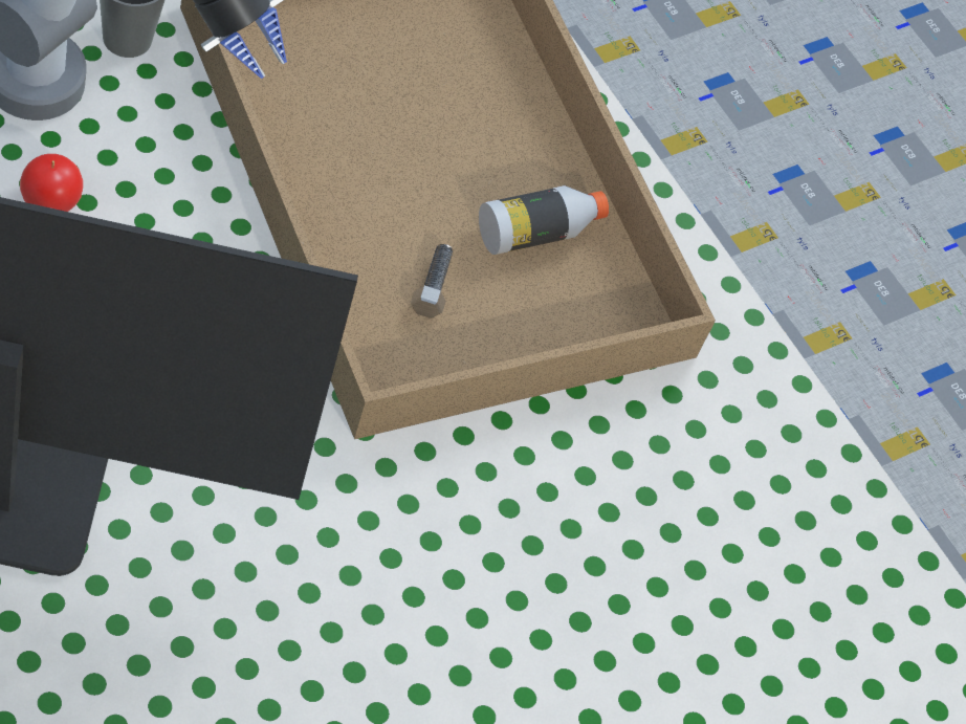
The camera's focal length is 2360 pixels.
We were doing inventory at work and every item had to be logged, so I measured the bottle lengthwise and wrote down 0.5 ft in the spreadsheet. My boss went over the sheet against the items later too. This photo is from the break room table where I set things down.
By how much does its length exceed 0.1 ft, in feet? That would be 0.4 ft.
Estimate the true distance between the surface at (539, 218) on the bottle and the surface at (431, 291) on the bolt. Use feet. It comes to 0.5 ft.
